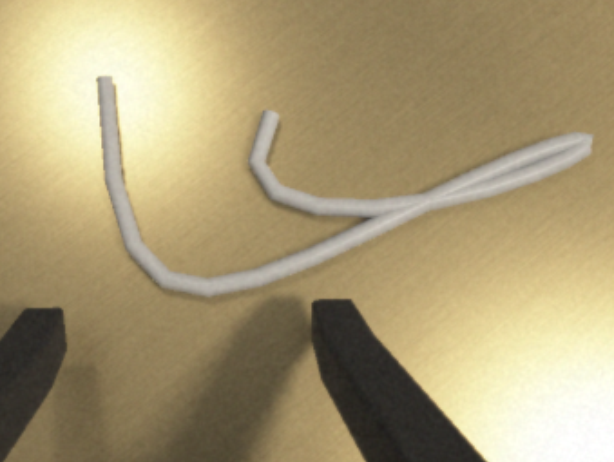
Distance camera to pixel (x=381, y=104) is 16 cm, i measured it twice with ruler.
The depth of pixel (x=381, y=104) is 16 cm.
